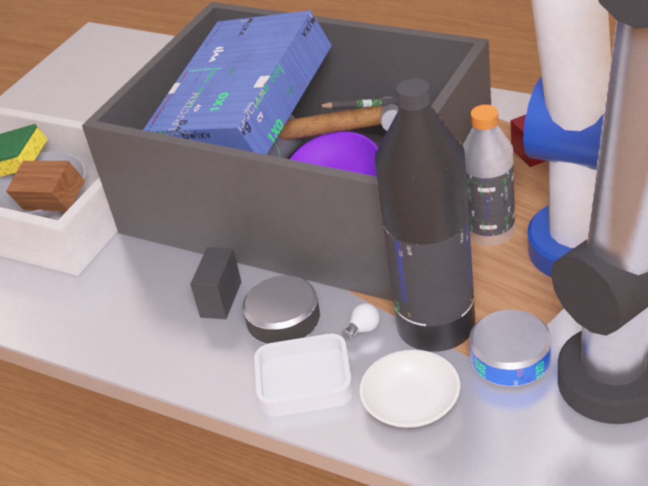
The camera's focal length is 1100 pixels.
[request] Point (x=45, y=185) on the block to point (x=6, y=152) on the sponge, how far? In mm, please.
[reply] approx. 109 mm
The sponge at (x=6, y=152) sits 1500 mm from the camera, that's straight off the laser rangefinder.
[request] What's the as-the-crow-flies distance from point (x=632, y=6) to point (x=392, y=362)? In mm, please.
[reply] approx. 527 mm
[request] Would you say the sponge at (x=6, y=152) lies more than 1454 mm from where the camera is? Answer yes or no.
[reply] yes
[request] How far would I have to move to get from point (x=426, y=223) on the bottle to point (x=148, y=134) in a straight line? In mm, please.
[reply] approx. 396 mm
